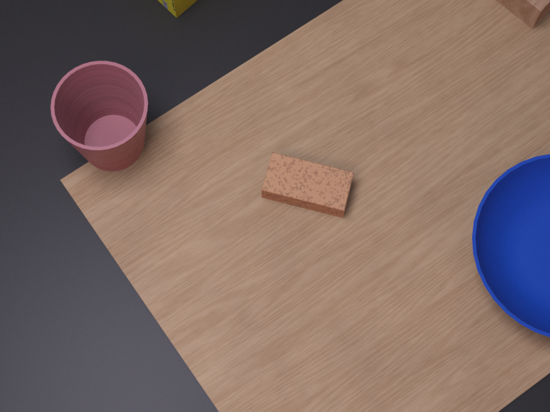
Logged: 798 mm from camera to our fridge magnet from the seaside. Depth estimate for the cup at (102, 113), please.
~951 mm
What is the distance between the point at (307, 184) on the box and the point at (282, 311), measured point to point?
~112 mm
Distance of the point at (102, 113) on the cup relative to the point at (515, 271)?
~392 mm
